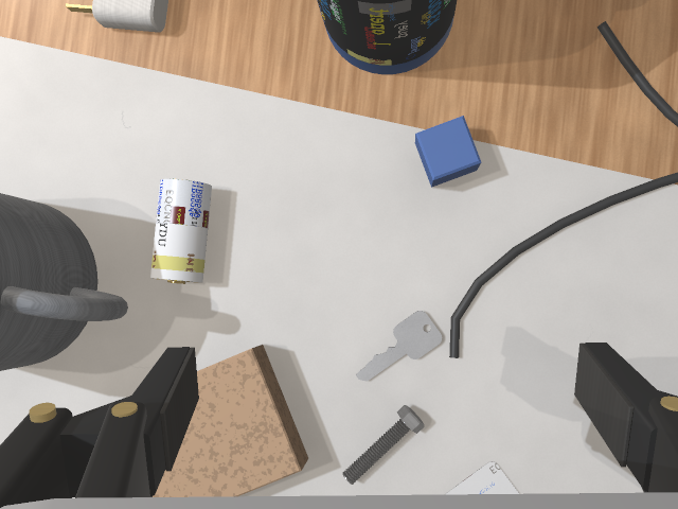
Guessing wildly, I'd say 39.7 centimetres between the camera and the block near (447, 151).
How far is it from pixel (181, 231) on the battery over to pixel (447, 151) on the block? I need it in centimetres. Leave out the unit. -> 13.5
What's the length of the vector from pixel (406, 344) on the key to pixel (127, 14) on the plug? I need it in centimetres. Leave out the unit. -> 22
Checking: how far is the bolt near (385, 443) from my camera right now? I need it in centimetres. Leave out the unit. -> 33.7
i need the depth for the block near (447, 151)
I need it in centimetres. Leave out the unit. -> 32.6
